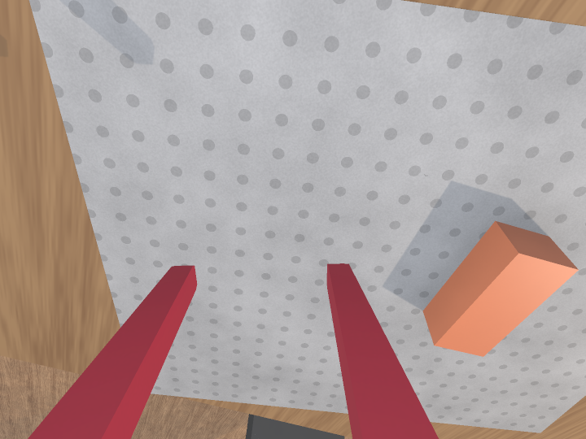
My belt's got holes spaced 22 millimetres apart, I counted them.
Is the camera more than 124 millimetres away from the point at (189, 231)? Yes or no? Yes
